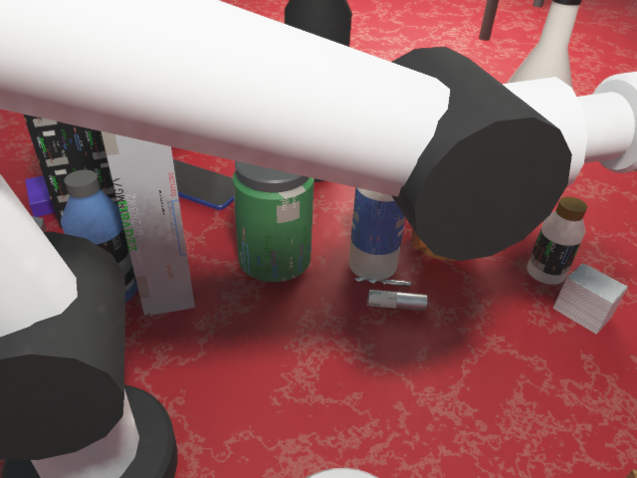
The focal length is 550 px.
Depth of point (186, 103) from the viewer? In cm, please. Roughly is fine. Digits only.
25

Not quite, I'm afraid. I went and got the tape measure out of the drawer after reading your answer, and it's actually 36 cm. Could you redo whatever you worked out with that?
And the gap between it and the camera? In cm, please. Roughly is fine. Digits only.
36

